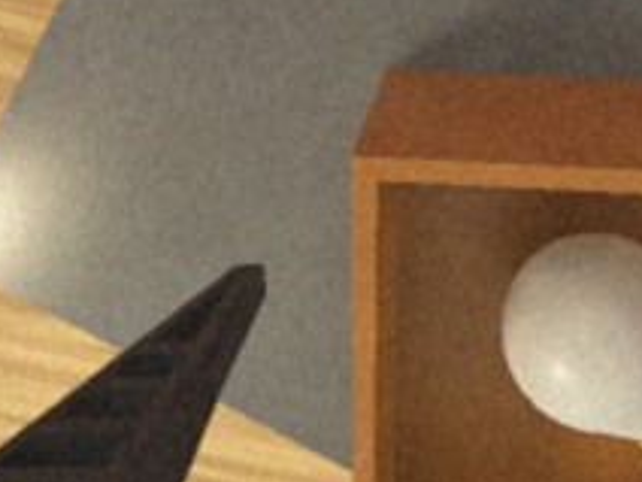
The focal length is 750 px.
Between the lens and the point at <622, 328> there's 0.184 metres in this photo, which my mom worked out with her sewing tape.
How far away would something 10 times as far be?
1.84 metres
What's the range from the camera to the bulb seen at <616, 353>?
approximately 0.184 metres
